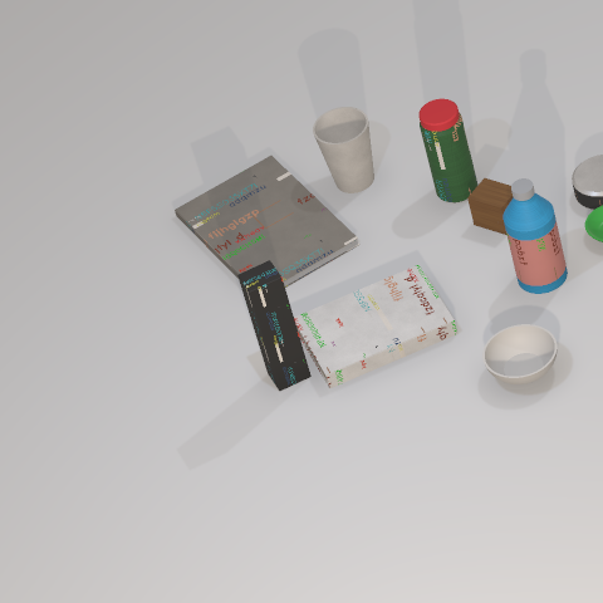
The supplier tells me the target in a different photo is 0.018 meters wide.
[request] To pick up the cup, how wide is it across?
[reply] It's about 0.07 meters across.
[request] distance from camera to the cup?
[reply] It's 5.14 meters away.
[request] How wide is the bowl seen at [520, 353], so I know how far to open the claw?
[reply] Around 0.1 meters across.
